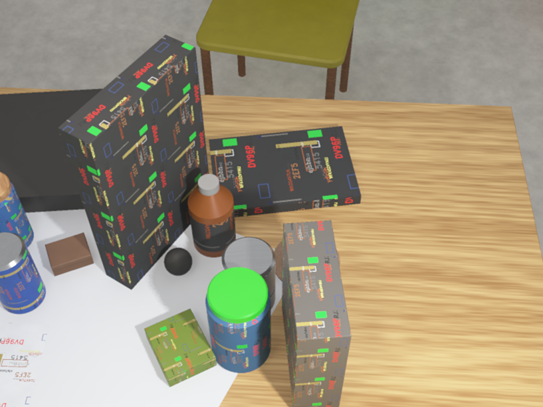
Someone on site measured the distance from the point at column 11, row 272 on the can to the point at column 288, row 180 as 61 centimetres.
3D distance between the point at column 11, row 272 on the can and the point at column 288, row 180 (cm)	61
